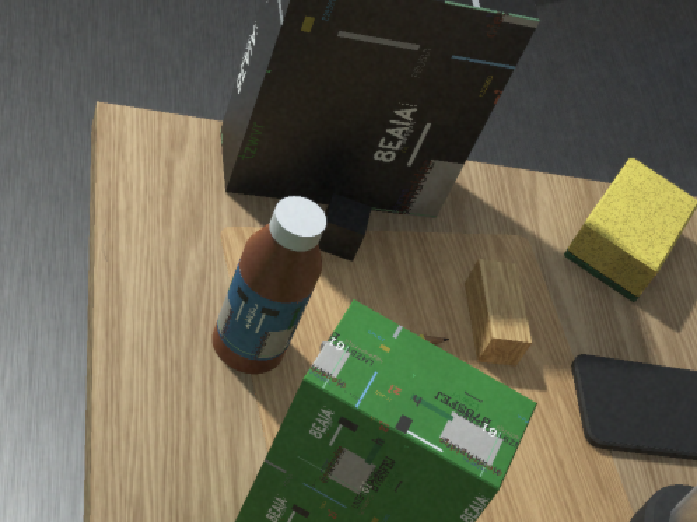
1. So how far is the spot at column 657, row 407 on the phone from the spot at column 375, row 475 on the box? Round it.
~34 centimeters
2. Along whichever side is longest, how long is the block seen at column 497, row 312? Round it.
~8 centimeters
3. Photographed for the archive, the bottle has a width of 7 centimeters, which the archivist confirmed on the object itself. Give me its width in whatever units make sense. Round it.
7 centimeters
